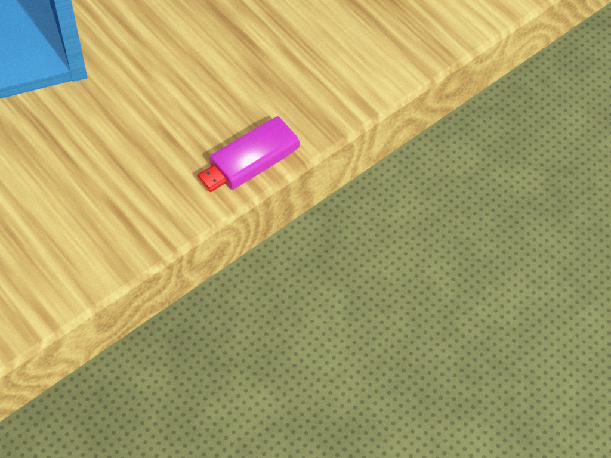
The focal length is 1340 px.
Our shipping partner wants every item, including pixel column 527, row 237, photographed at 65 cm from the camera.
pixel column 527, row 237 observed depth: 138 cm.
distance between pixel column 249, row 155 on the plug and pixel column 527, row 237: 96 cm.
